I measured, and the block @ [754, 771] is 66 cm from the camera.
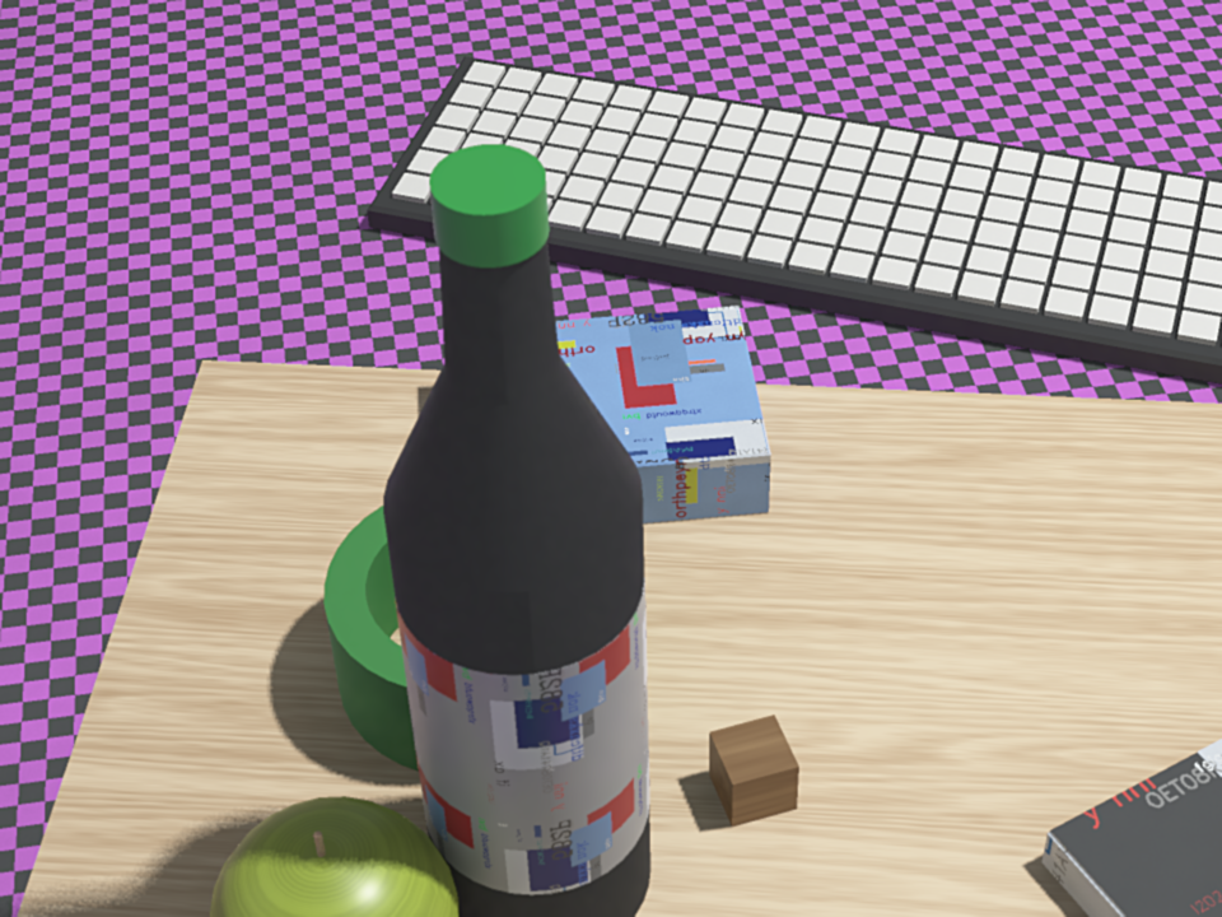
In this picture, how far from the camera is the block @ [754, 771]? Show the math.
Distance from the camera = 66.0 cm (from the question)
No estimate is needed, so the answer is 66.0 cm.
